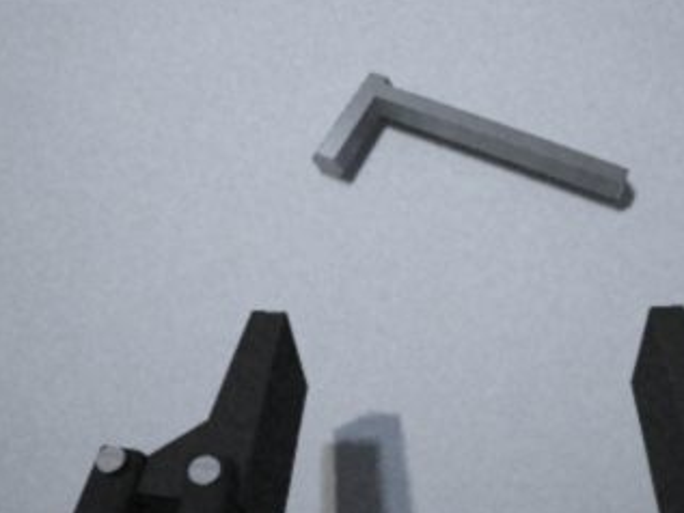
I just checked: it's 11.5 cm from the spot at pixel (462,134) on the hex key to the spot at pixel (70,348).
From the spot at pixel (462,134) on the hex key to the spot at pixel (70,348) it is 11.5 cm.
